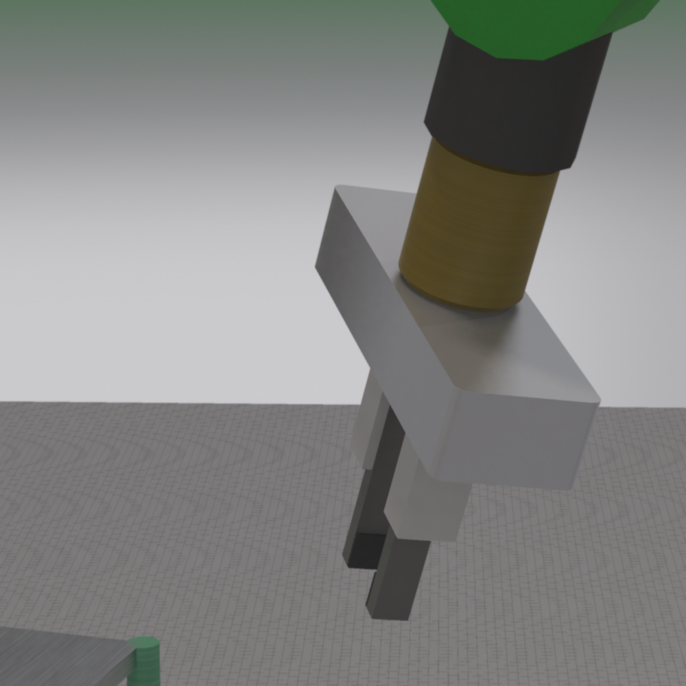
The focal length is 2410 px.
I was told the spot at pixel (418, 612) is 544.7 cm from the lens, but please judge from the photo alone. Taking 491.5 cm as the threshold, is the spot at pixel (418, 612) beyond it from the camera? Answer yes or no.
no
